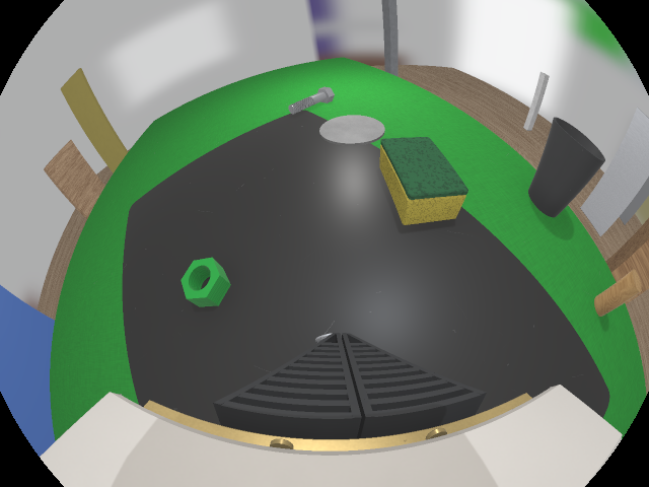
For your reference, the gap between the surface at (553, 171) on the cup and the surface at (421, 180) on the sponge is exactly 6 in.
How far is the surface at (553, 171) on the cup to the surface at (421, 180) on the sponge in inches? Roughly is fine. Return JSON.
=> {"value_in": 6}
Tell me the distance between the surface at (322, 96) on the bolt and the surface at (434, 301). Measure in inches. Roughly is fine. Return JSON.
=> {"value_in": 14}
